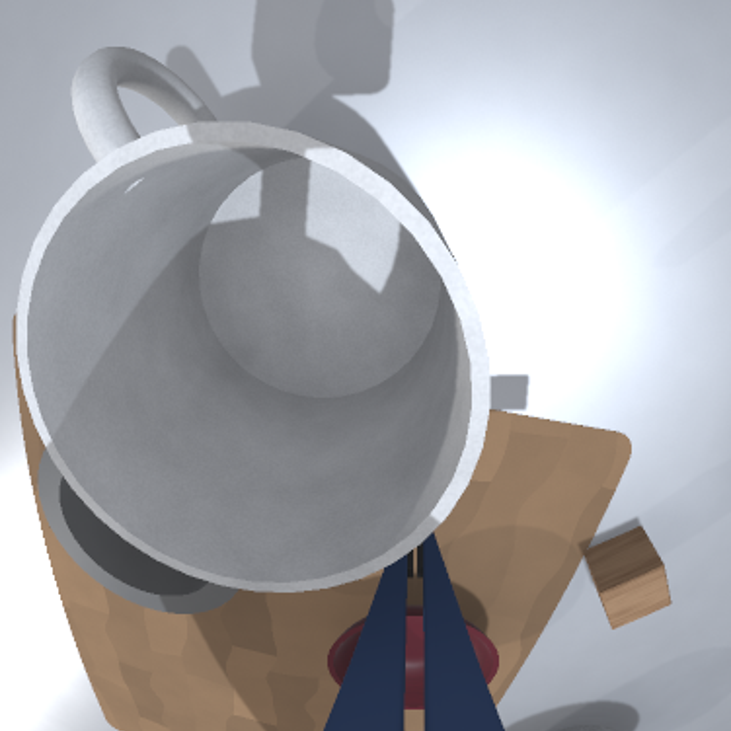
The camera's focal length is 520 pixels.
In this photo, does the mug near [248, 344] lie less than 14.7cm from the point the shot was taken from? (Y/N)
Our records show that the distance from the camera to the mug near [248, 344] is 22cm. N
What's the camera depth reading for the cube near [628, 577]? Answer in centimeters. 22cm
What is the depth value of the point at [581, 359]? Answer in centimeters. 21.5cm
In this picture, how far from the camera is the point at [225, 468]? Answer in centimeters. 16.4cm
